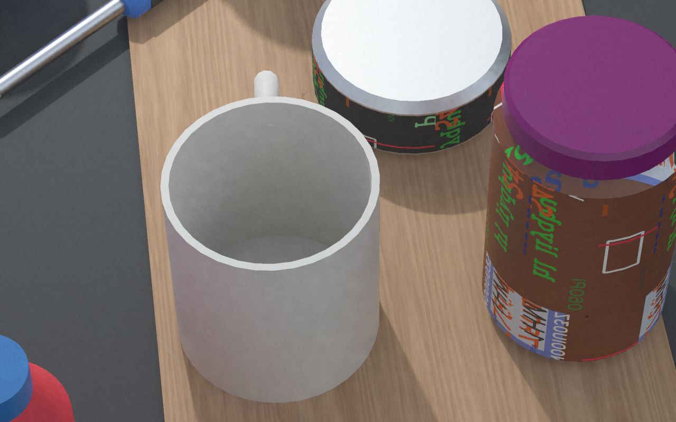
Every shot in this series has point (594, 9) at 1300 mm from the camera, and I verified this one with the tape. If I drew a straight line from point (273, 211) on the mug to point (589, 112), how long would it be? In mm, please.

Roughly 214 mm

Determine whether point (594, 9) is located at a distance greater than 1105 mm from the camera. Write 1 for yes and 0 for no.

1

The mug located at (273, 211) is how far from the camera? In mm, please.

Roughly 1179 mm

